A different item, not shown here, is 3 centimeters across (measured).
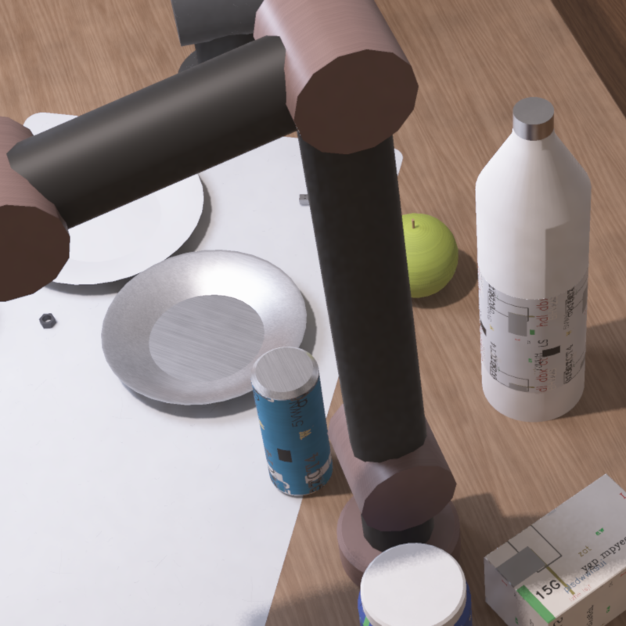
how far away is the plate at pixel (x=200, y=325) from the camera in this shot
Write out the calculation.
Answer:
True size ≈ 18.1 cm
Edge pixels: (102, 344), (305, 310)
Apparent size = √((305 − 102)² + (344 − 310)²) = 206 px
Focal length ≈ 1710 px
Depth = focal length × true size ÷ apparent size = 1710 × 18.1 ÷ 206 = 150.2 cm
